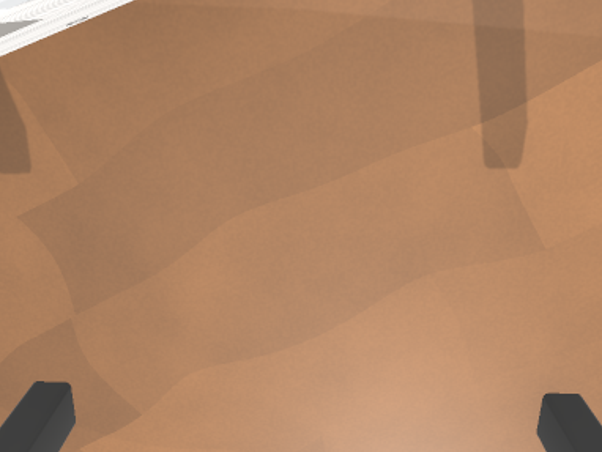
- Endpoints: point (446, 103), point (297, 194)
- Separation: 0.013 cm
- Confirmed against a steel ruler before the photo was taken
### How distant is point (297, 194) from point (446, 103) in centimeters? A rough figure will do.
It looks closer to 4 cm, so I'd double-check that 0.013 cm.

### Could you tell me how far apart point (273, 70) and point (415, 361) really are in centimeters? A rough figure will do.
8 cm

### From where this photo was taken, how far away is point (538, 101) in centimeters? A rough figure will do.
12 cm

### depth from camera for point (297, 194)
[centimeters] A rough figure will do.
12 cm

